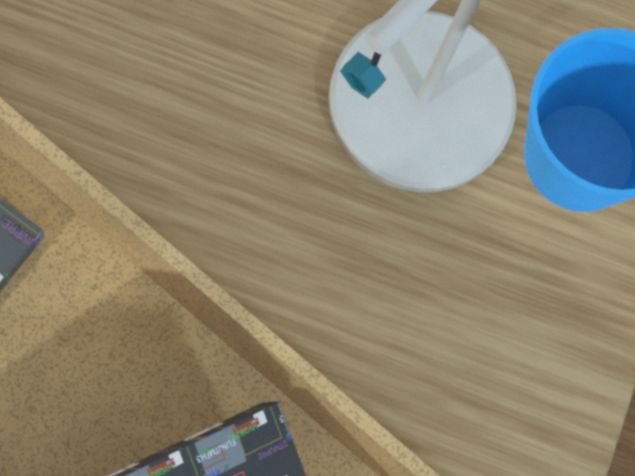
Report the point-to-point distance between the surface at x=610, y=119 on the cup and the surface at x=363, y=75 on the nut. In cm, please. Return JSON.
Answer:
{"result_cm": 14.5}
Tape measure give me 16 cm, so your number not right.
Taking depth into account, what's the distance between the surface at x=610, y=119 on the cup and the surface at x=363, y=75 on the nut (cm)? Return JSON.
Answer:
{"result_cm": 16}
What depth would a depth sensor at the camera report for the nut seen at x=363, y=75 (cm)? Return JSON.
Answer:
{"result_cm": 102.2}
